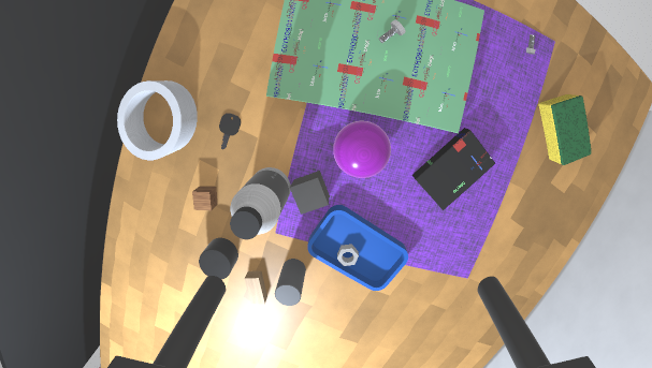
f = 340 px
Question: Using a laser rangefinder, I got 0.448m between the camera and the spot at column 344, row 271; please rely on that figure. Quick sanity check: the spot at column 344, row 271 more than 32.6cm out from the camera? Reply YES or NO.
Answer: YES

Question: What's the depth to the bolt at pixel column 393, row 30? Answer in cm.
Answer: 34.5cm

